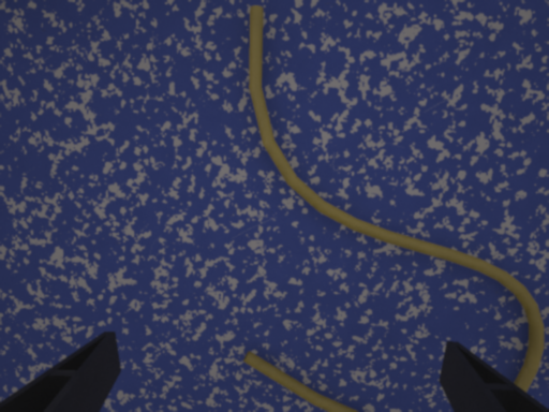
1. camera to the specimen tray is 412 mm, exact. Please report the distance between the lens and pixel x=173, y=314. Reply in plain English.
180 mm, roughly.
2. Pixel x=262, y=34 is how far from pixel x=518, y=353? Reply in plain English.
About 193 mm, straight-line.
